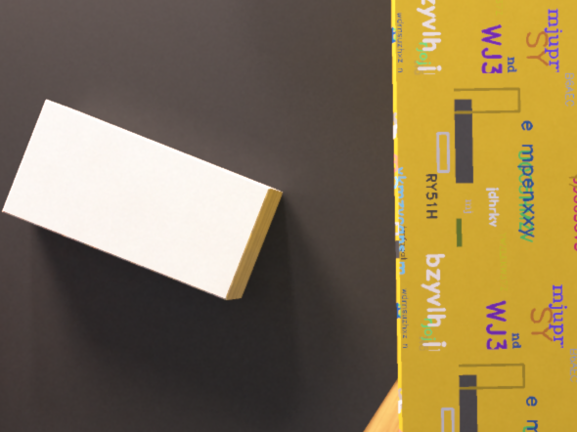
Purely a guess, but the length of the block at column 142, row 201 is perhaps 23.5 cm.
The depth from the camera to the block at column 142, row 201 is 49.1 cm.
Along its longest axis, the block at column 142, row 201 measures 8.4 cm.
